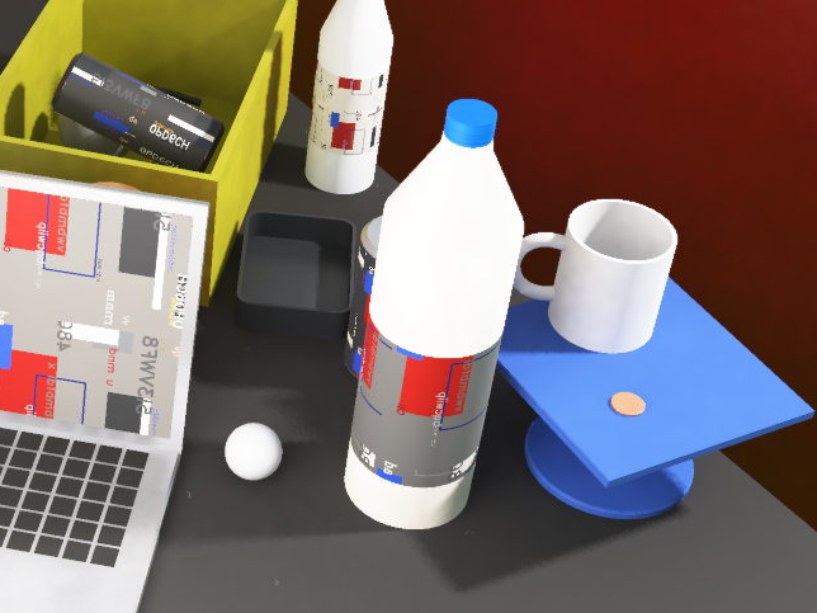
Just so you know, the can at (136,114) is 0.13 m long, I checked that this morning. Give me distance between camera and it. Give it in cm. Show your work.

Real span = 13.0 cm (from the question)
Edges: (61, 78), (212, 154)
Span in pixels = sqrt((212 - 61)**2 + (154 - 78)**2) = 169 px
Focal length ~ 1820 px
Distance from the camera = focal length * real span / span in pixels = 1820 * 13.0 / 169 = 140.0 cm
